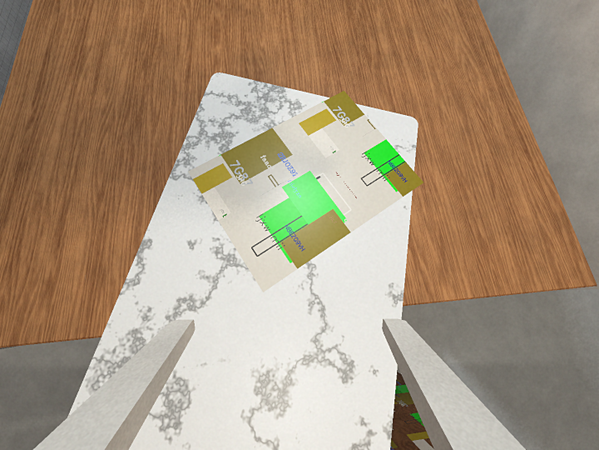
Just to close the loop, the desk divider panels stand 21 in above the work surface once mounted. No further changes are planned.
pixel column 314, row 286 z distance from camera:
13.2 in
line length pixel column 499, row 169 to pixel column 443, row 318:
41.3 in
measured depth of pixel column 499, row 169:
16.2 in
